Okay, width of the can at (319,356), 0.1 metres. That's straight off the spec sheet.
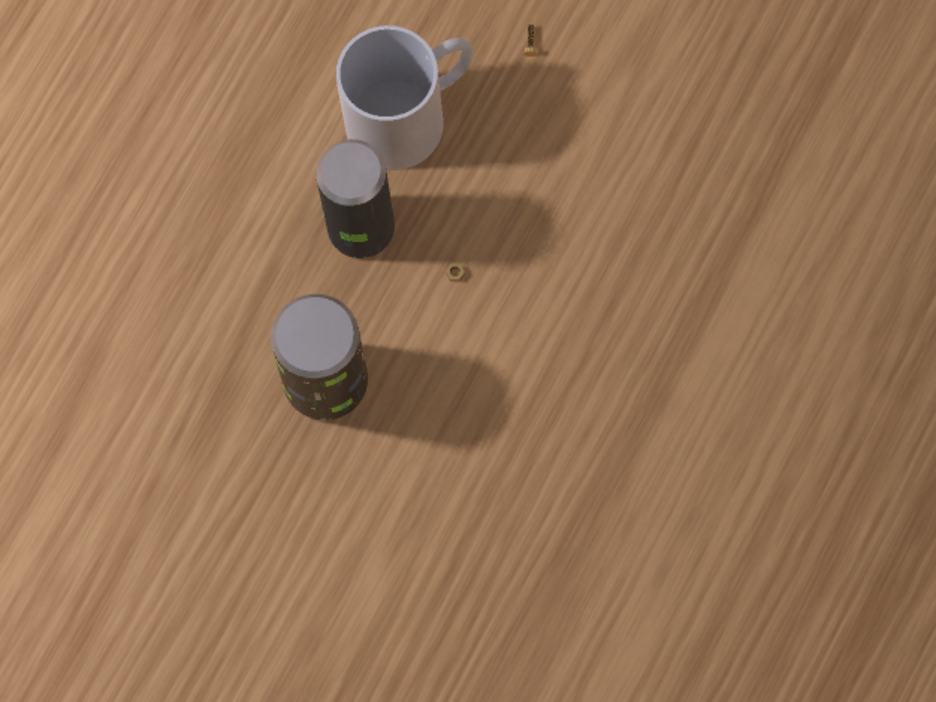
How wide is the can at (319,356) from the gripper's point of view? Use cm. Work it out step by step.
Real size = 10.0 cm (given)
So the width is 10.0 cm.
